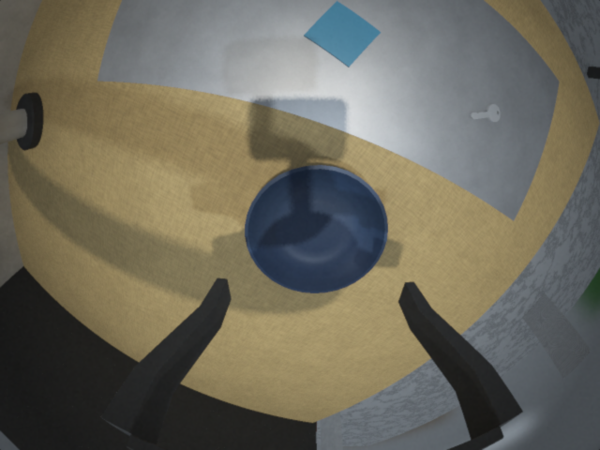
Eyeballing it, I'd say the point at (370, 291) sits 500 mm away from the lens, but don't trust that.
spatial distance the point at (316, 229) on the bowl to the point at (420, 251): 121 mm
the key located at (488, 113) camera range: 159 mm
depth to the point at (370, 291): 257 mm
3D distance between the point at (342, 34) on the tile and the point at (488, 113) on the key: 161 mm
